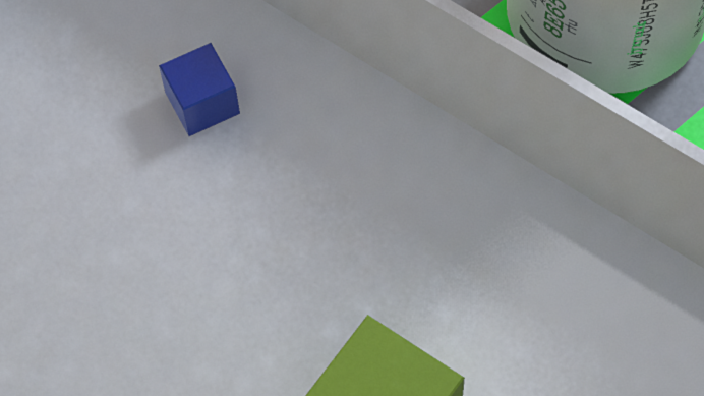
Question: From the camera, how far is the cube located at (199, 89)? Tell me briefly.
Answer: Roughly 70.7 centimetres.

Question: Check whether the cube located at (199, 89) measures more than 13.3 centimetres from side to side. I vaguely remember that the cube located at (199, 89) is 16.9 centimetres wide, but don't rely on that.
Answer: no

